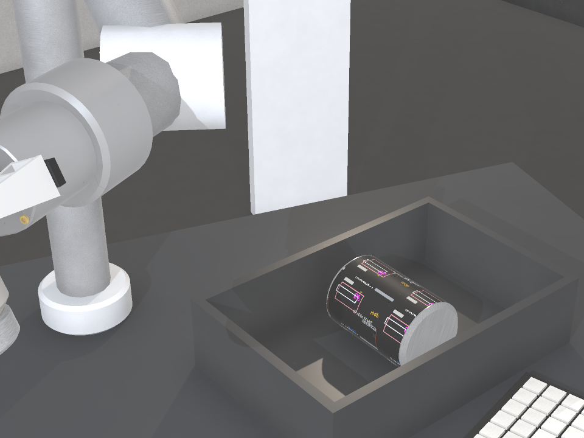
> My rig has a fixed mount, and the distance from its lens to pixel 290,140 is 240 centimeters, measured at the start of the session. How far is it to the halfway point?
It works out to 120 centimeters.
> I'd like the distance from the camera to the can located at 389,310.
The depth is 78.9 centimeters.
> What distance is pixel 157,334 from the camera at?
86 centimeters from the camera.
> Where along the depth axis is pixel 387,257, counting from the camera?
That's 91 centimeters.
